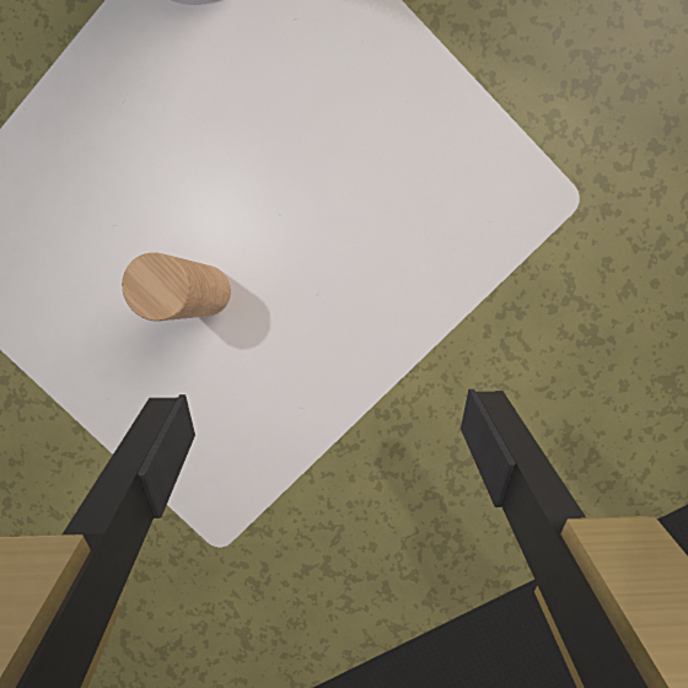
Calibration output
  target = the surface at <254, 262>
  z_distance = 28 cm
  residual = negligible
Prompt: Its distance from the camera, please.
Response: 28 cm.

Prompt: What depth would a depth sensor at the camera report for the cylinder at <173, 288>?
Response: Approximately 21.1 cm.

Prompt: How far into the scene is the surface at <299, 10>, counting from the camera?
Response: Approximately 26.1 cm.

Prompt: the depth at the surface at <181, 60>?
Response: Approximately 26.7 cm.

